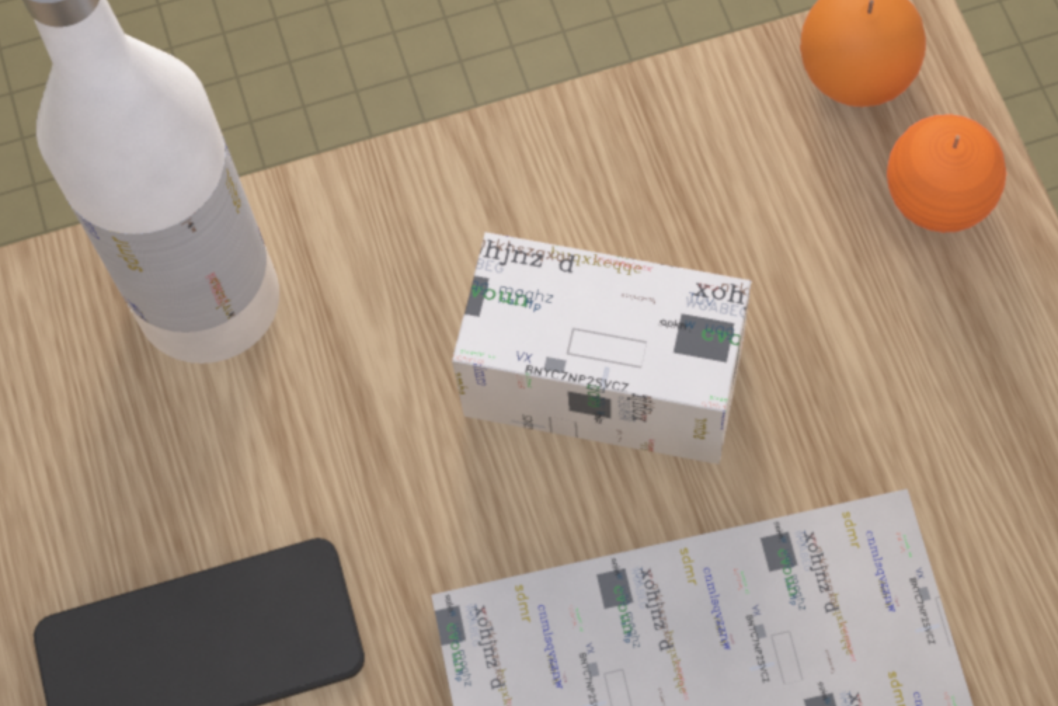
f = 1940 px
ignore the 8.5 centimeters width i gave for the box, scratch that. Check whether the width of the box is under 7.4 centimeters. no
